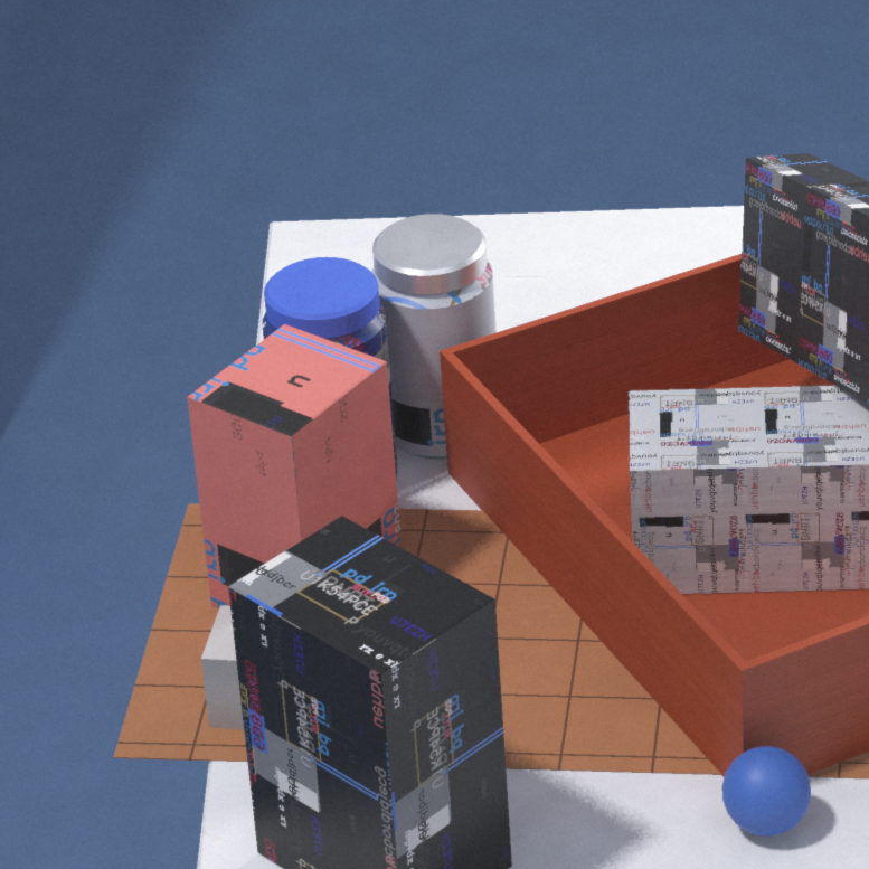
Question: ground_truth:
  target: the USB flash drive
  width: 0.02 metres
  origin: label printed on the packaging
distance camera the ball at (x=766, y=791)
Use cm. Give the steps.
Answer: True size ~ 3.9 cm
Endpoints: (723, 790), (810, 790)
Size in pixels = 810 - 723 = 87 px
Focal length ~ 3930 px
Depth = focal length * true size / size in pixels = 3930 * 3.9 / 87 = 176.2 cm
